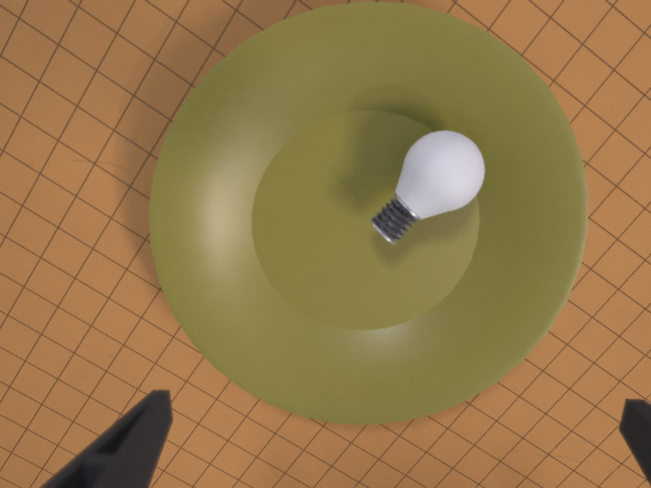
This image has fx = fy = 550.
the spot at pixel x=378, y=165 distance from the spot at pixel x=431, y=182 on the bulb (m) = 0.029
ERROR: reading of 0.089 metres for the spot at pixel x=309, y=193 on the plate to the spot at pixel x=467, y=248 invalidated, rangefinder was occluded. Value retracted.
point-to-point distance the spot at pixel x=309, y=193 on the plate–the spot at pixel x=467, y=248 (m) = 0.058
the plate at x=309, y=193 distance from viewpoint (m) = 0.187
